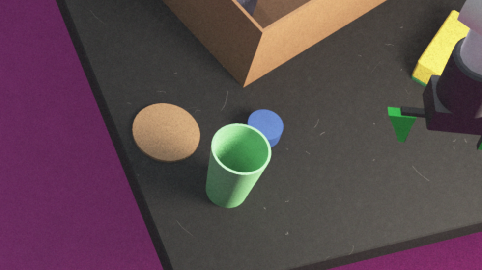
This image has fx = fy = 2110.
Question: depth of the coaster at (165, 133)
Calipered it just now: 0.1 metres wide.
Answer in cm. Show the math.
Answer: Actual span ≈ 10.0 cm (from the question)
Edges: (132, 132), (199, 132)
Apparent span = 199 − 132 = 67 px
Distance = focal length × actual span / apparent span = 2110 × 10.0 / 67 = 314.9 cm
